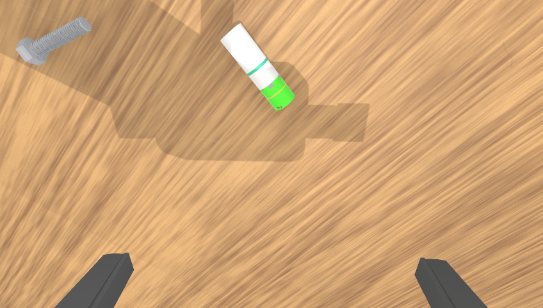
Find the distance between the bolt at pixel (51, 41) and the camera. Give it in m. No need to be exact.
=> Around 0.15 metres.
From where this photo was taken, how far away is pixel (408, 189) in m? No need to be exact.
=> Looks like 0.21 metres.
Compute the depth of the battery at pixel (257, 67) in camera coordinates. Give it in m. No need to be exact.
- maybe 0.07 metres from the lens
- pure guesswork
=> 0.15 metres from the camera.
